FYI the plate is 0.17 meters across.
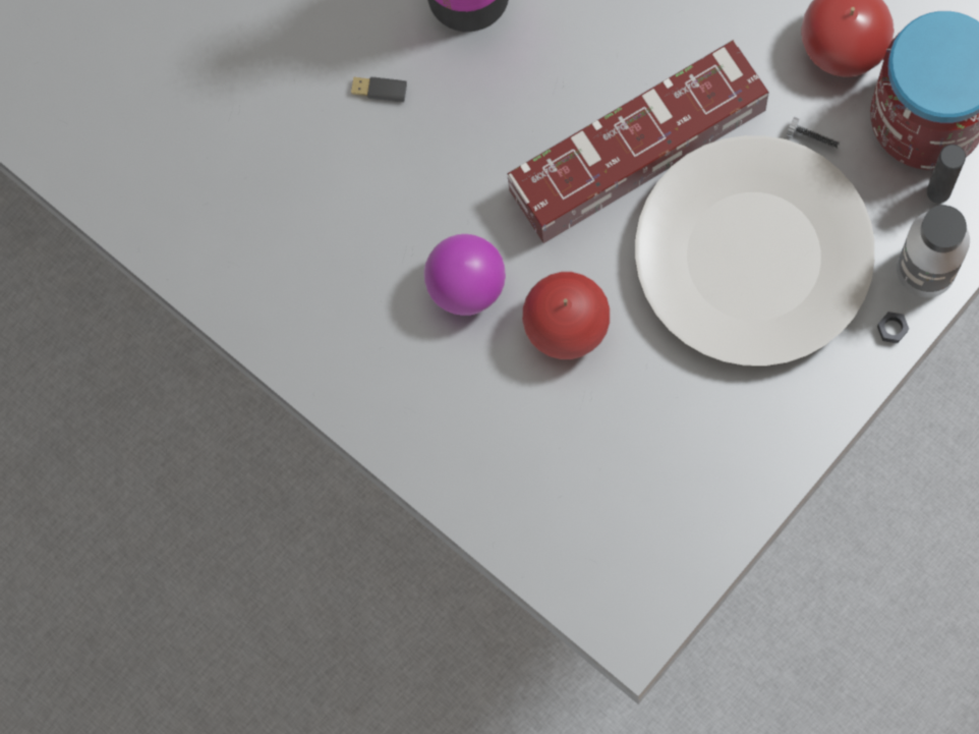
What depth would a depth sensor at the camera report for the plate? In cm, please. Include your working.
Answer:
True size = 17.0 cm (your figure)
Edge pixels: (636, 250), (874, 250)
Apparent size = 874 − 636 = 238 px
Focal length ≈ 2570 px
Distance = focal length × true size / apparent size = 2570 × 17.0 / 238 = 183.6 cm
